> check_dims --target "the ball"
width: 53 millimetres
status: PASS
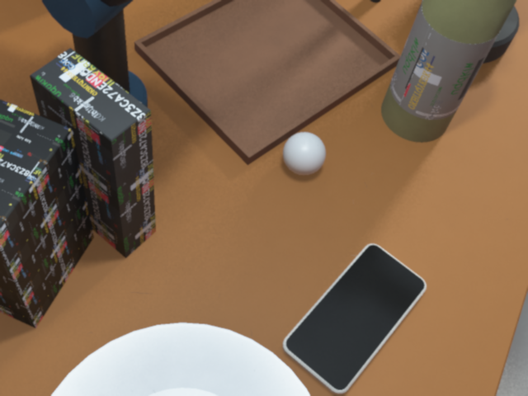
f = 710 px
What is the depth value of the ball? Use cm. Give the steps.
Physical size ≈ 5.3 cm (as stated)
Opposite edges: (283, 153), (325, 153)
Size in the image = 325 - 283 = 42 px
Distance = focal length * physical size / size in the image = 710 * 5.3 / 42 = 89.6 cm
